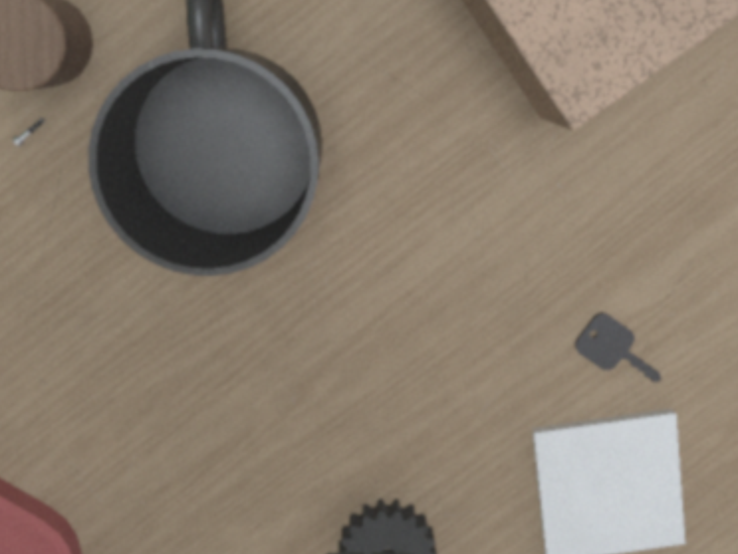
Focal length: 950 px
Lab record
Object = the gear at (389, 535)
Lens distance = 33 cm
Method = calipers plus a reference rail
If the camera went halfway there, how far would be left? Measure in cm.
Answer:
16.5 cm
